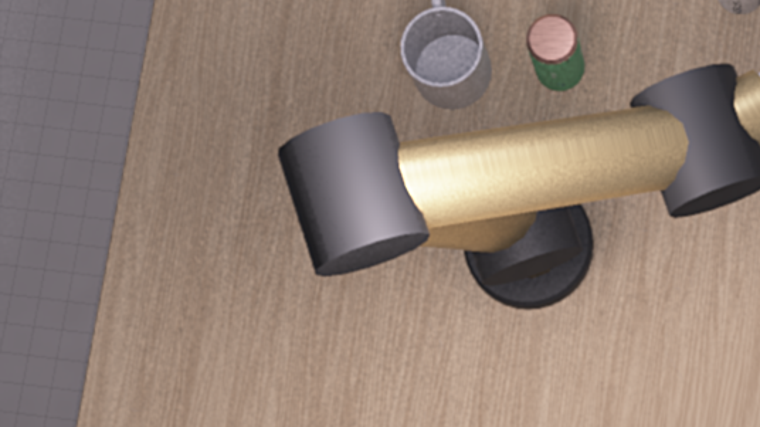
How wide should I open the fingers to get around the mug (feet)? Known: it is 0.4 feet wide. 0.4
